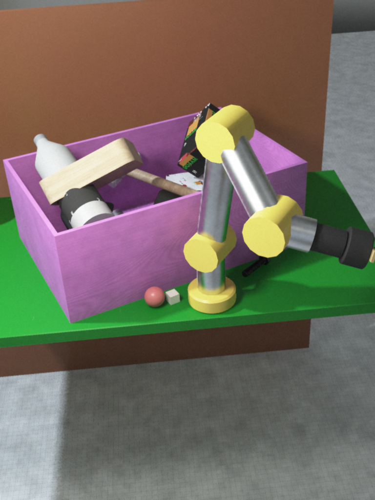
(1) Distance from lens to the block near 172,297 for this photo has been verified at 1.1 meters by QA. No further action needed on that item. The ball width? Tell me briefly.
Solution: 0.03 meters
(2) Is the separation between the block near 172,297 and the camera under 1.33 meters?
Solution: yes
